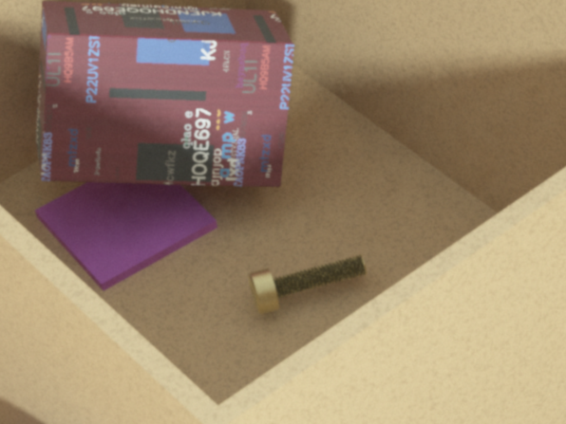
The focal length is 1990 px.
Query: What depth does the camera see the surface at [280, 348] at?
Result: 1030 mm
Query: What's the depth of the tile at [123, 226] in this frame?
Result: 1099 mm
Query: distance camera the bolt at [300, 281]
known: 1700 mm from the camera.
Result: 1700 mm
